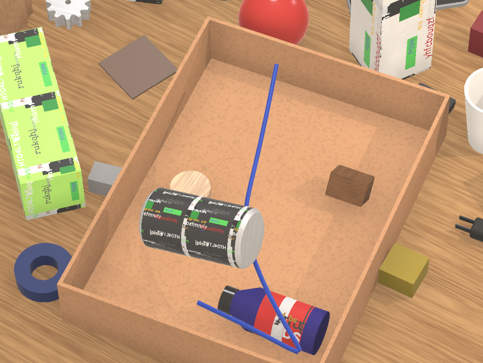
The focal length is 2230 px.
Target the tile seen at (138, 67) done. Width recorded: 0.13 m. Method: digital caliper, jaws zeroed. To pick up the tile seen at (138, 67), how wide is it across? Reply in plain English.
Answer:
I'll go with the given 0.13 m.
